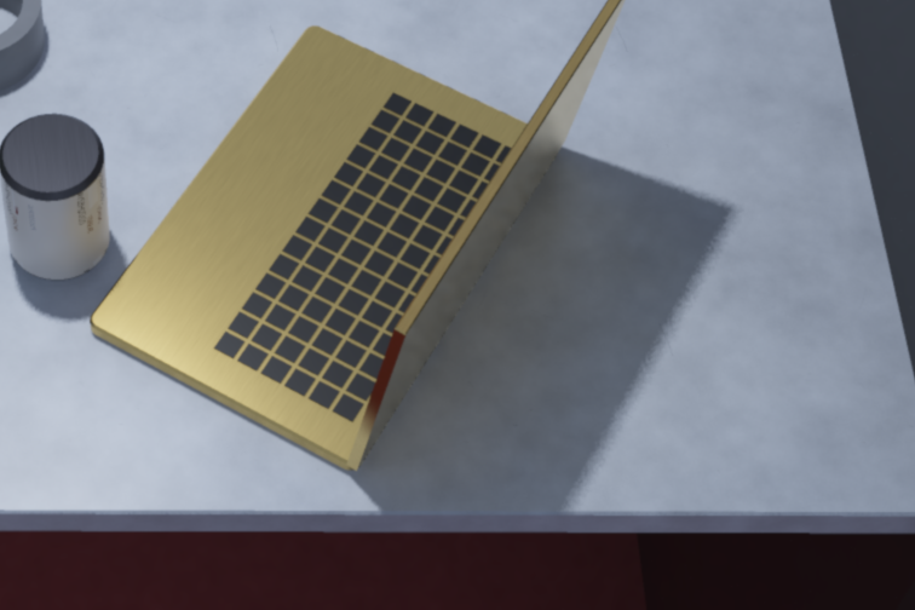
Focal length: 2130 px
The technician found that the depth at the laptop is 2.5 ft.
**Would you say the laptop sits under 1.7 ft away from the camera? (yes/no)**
no

